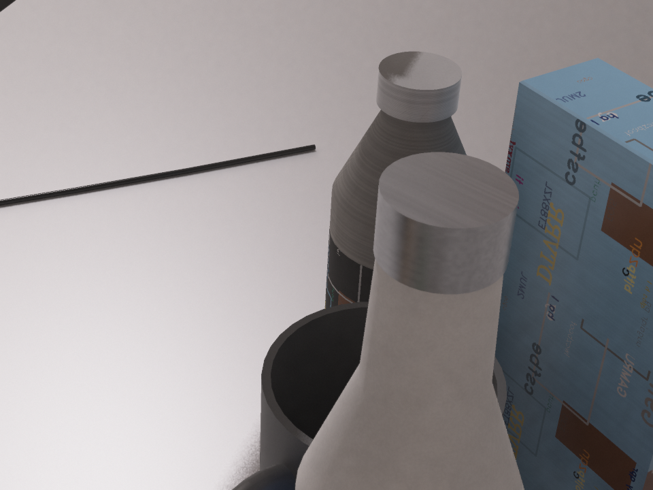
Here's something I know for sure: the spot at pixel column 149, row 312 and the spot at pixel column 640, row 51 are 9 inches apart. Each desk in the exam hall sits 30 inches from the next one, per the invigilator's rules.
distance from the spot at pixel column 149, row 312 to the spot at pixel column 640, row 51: 9 inches
